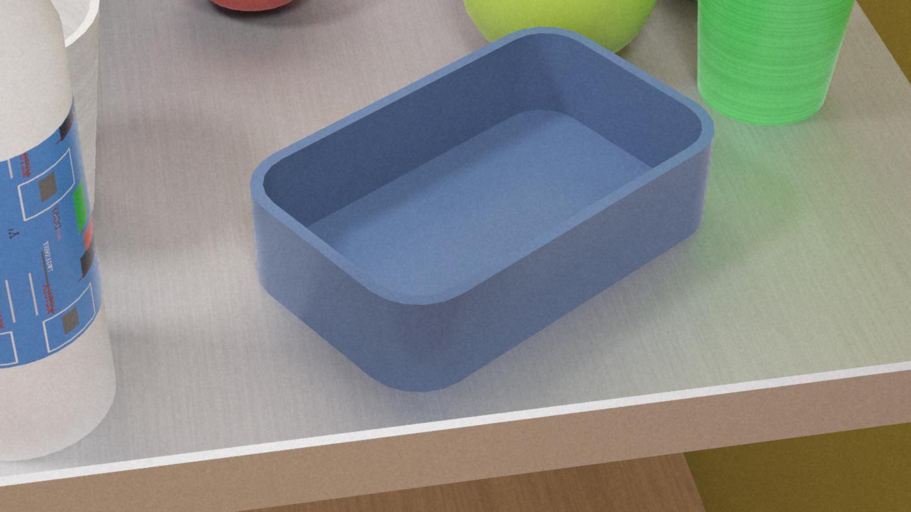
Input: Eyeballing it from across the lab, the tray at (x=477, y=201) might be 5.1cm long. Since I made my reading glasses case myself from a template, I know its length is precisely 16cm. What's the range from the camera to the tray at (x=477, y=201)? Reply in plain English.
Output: The depth of the tray at (x=477, y=201) is 66.1cm.
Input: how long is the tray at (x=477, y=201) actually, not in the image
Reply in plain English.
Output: The longest visible dimension of the tray at (x=477, y=201) is 15.9cm.
